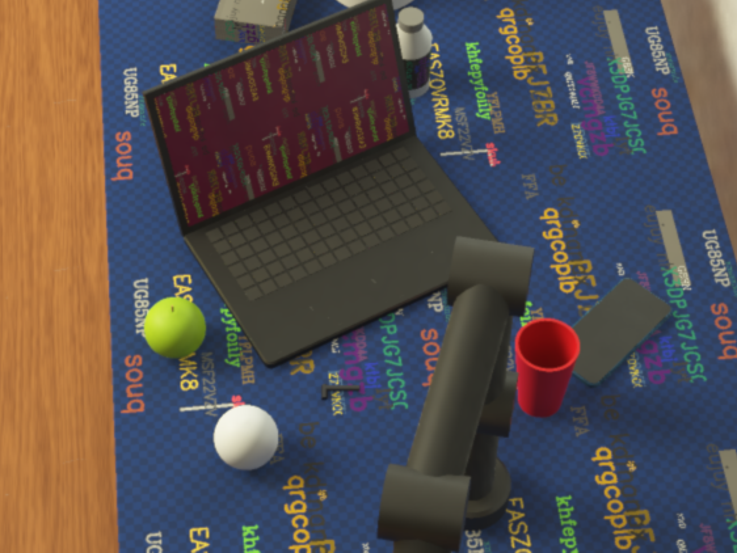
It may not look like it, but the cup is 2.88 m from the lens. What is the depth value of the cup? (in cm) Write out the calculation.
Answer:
Distance from the camera ≈ 288.0 cm (from the question)
No estimate is needed, so the answer is 288.0 cm.
